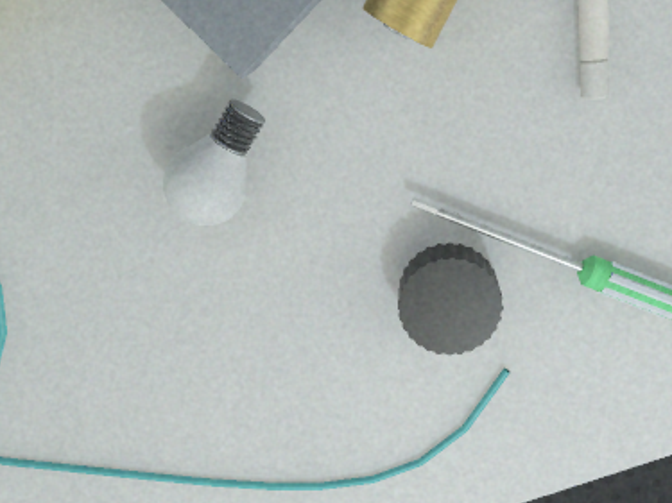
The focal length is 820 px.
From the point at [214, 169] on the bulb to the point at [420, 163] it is 0.073 m.
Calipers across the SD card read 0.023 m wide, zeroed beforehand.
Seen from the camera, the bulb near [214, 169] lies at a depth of 0.284 m.
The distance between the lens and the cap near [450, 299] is 0.297 m.
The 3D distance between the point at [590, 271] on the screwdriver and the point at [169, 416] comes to 0.18 m.
